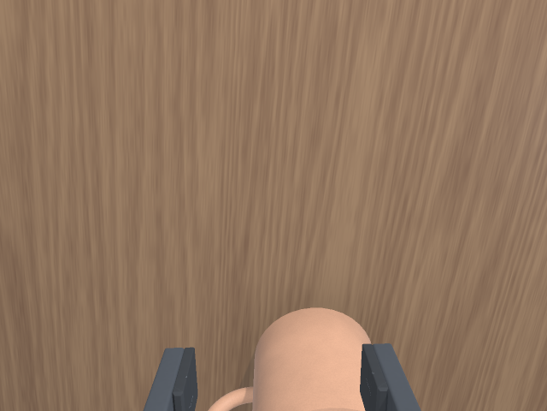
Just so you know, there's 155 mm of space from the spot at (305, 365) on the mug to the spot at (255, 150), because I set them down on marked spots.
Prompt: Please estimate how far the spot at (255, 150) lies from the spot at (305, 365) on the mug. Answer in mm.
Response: 155 mm

